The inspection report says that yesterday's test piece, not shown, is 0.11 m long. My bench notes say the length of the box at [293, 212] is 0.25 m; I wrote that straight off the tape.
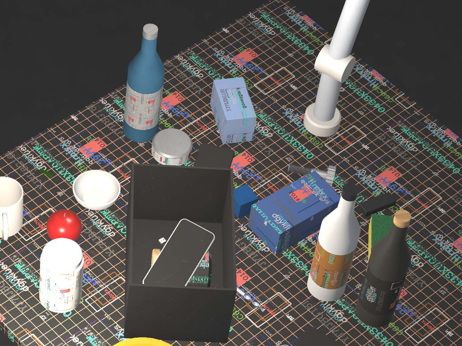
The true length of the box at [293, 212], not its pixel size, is 0.25 m.
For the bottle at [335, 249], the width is 0.1 m.
